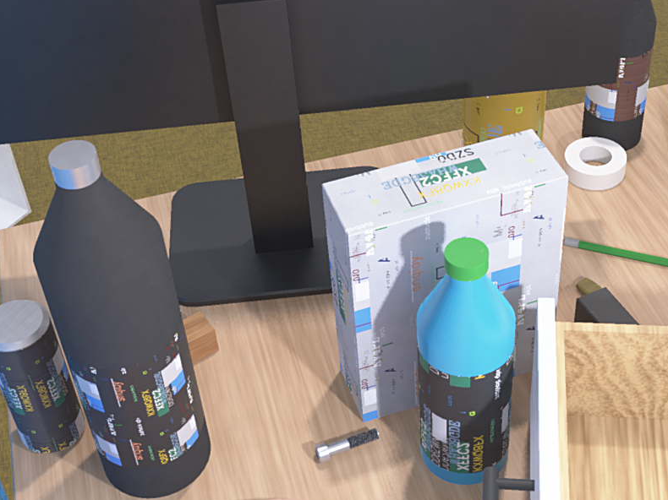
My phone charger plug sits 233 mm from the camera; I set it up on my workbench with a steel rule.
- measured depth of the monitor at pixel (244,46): 941 mm
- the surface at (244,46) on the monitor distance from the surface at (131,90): 117 mm
